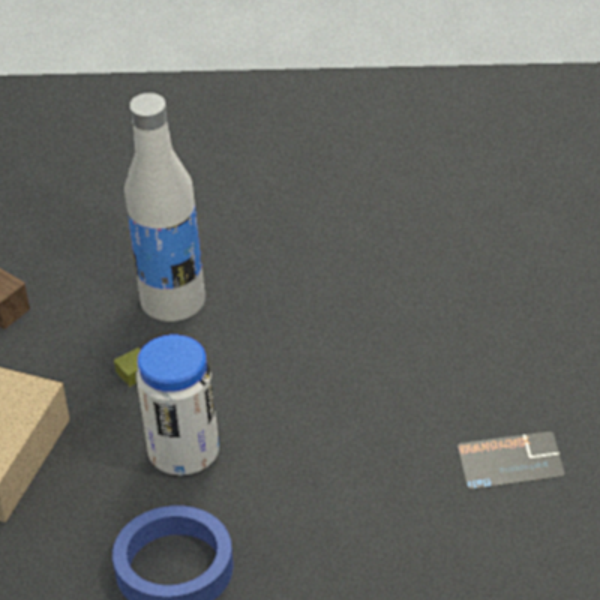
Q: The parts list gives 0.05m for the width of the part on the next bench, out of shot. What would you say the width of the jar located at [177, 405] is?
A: 0.06m
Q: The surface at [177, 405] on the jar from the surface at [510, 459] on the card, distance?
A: 0.3m
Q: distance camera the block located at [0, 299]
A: 2.09m
